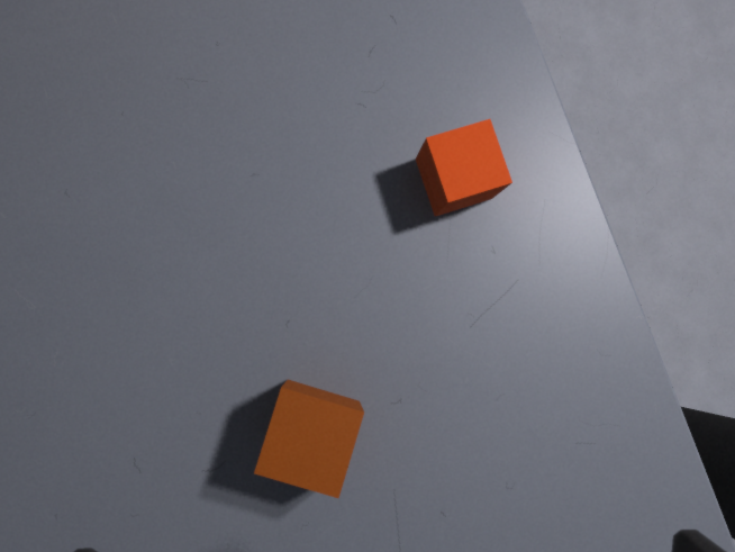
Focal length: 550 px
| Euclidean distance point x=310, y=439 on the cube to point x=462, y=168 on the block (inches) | 4.6 |
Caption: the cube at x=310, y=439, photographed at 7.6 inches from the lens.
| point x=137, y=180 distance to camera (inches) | 9 |
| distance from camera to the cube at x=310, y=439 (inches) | 7.6 |
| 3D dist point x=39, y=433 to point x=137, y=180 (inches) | 4.3 |
